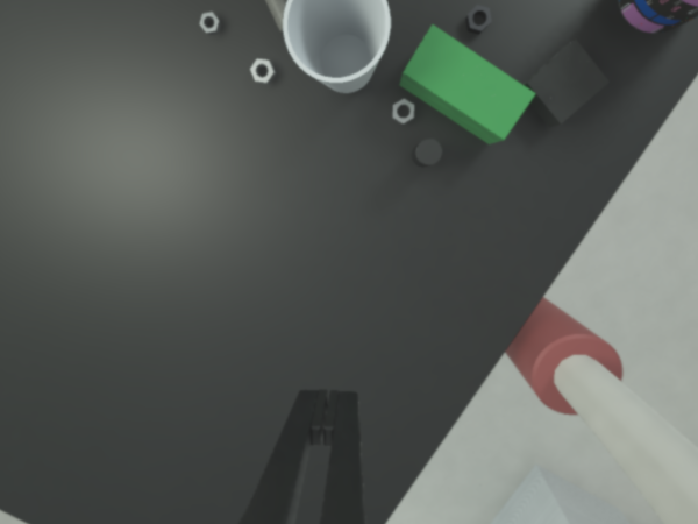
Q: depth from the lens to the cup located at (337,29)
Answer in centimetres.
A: approx. 35.9cm
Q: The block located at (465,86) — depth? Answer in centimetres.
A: approx. 33.3cm
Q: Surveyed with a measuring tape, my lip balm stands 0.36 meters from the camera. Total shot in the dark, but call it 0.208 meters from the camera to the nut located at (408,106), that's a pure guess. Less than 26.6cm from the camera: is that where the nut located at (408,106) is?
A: nope
